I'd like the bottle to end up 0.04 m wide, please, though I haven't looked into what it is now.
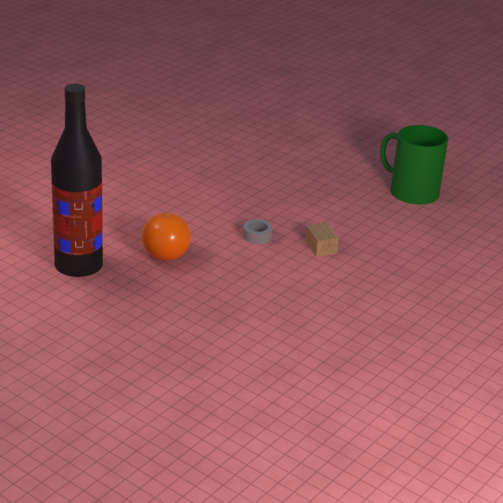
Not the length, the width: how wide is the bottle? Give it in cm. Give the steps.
Depth ≈ 178.6 cm
Edges: (52, 180), (101, 180)
Apparent size = 101 − 52 = 49 px
Focal length ≈ 1200 px
Physical size = depth × apparent size ÷ focal length = 178.6 × 49 ÷ 1200 = 7.3 cm
